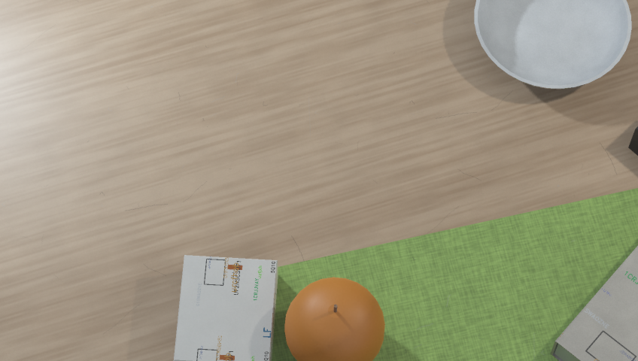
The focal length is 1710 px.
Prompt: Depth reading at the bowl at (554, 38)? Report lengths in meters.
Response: 1.43 m.

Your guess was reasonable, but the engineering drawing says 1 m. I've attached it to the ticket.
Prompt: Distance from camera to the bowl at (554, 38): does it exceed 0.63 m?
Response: Yes.

